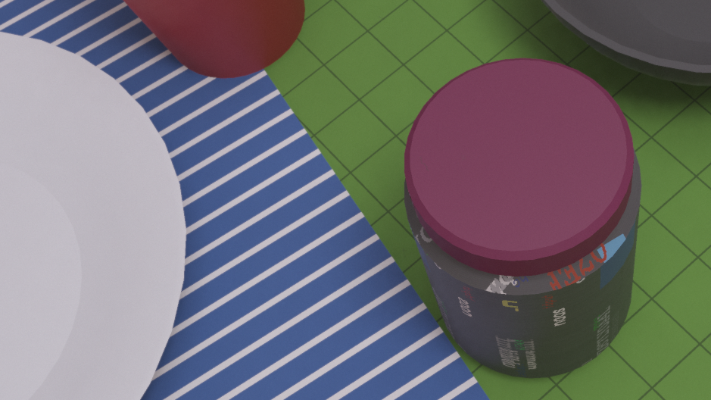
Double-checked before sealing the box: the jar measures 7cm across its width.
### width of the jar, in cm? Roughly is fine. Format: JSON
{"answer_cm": 7}

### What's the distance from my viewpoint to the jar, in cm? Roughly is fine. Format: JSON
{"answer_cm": 31}

